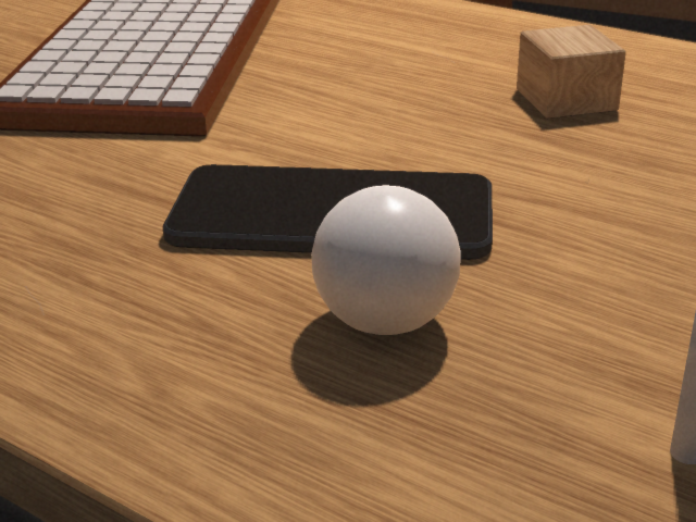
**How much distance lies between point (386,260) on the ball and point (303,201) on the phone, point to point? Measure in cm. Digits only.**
12.2

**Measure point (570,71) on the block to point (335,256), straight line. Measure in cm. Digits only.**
24.9

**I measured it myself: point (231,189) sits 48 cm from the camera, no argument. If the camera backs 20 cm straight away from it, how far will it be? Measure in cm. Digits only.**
68

